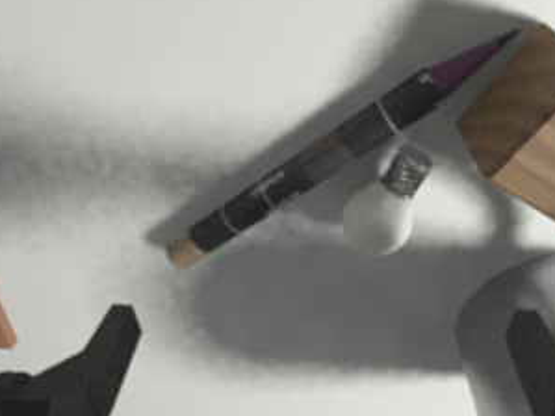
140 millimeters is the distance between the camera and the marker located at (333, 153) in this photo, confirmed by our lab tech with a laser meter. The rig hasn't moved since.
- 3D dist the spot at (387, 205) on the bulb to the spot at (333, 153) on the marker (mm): 22
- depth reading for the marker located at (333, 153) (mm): 140
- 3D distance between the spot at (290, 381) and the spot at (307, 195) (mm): 107
